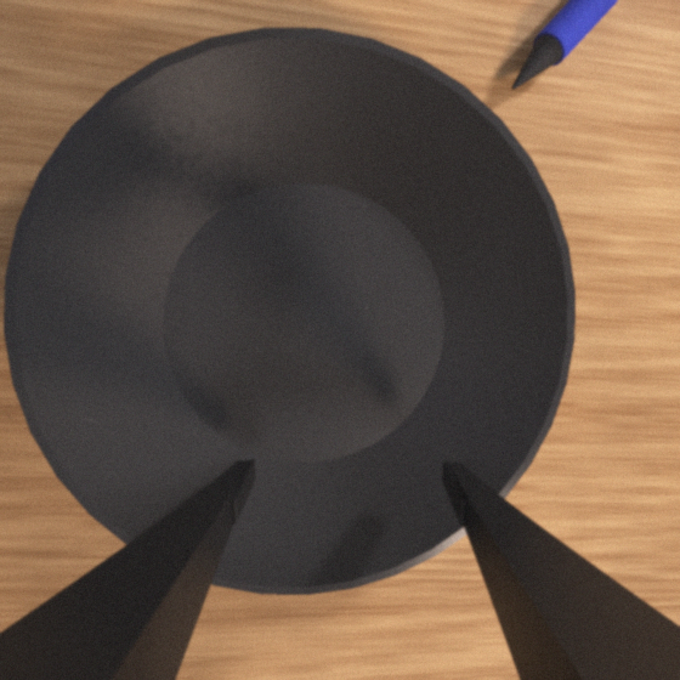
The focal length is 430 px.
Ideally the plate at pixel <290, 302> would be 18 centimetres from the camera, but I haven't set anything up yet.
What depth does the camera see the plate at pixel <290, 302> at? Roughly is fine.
15 centimetres

